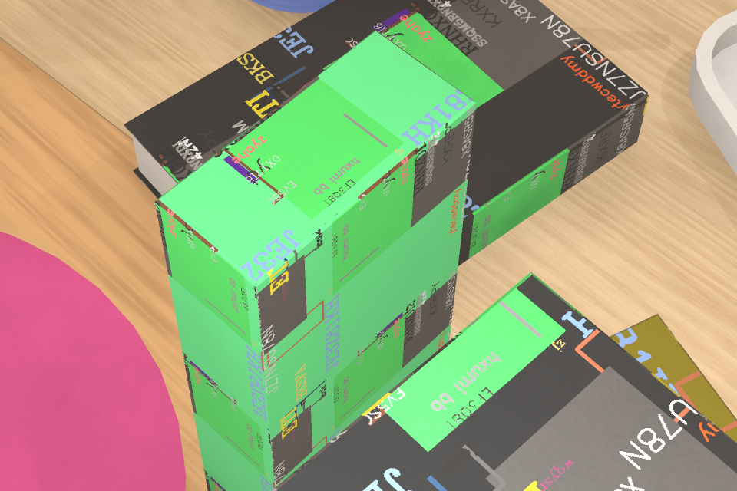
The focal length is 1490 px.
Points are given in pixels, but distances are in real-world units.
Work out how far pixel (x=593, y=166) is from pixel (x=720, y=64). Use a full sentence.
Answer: As the crow flies, pixel (x=593, y=166) to pixel (x=720, y=64) is 84 millimetres.
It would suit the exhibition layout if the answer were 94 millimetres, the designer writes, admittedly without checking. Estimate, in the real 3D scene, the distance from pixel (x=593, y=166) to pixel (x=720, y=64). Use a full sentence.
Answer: Measured in 3D, the distance from pixel (x=593, y=166) to pixel (x=720, y=64) is 84 millimetres.
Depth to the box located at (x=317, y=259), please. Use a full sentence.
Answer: The depth of the box located at (x=317, y=259) is 389 millimetres.
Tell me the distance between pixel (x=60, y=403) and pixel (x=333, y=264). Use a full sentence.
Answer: Taking depth into account, pixel (x=60, y=403) and pixel (x=333, y=264) are 187 millimetres apart.
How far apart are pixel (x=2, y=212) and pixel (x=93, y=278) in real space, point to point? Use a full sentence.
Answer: The segment joining pixel (x=2, y=212) and pixel (x=93, y=278) has a length of 51 millimetres.
